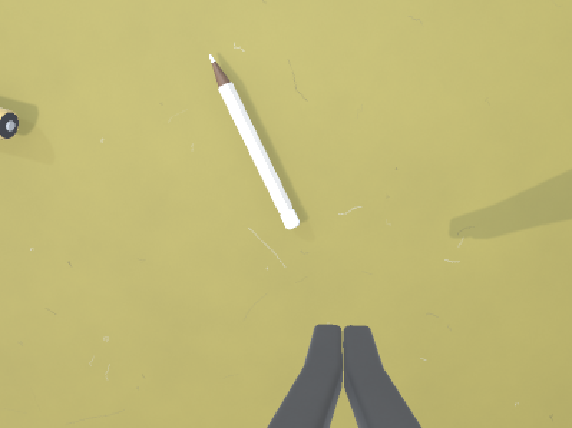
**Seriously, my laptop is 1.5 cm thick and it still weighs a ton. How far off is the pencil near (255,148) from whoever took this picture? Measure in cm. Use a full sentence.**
Seen from the camera, the pencil near (255,148) lies at a depth of 21.9 cm.

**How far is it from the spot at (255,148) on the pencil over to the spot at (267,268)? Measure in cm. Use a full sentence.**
The distance from the spot at (255,148) on the pencil to the spot at (267,268) is 6.2 cm.

